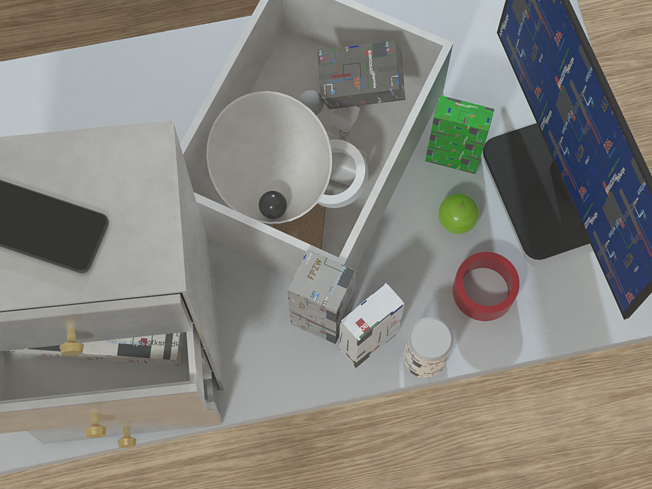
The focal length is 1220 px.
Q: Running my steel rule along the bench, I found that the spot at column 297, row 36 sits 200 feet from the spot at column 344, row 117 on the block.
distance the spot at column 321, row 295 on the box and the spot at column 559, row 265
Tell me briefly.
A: It's about 1.4 feet.
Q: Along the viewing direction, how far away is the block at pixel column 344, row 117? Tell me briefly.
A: Close to 6.3 feet.
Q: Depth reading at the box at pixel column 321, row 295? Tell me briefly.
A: It's roughly 5.7 feet from the lens.
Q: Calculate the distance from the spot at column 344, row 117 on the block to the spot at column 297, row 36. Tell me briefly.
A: That 200 feet doesn't fit this picture. I'd estimate 0.8 feet.
